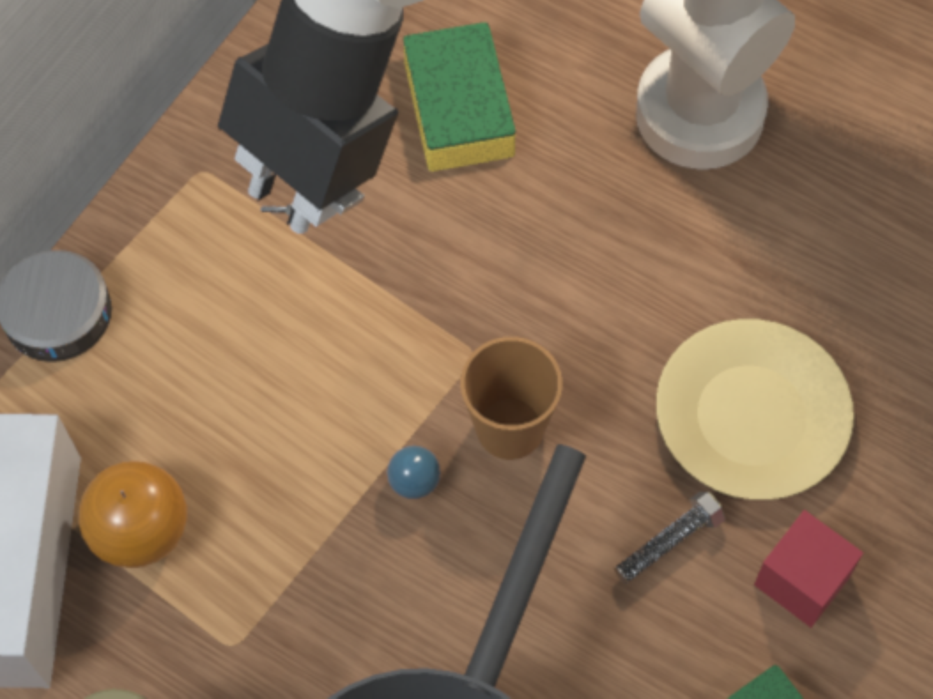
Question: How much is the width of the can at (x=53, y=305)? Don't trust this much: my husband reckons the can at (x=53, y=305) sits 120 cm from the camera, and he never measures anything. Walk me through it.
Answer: Distance from the camera ≈ 140.4 cm
Edges: (4, 330), (102, 281)
Apparent size = √((102 - 4)² + (330 - 281)²) = 110 px
Focal length ≈ 1820 px
True size = distance from the camera · apparent size / focal length = 140.4 · 110 / 1820 = 8.5 cm
